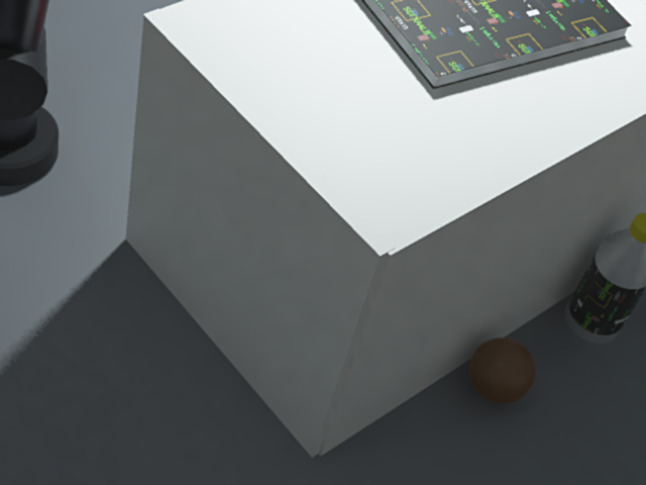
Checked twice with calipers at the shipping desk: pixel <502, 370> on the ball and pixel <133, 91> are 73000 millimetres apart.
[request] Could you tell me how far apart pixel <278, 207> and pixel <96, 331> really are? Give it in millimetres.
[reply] 291 millimetres
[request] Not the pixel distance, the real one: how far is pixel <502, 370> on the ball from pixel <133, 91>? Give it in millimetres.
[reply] I think there's been a mix-up: it looks like 560 millimetres, not 73000 millimetres.
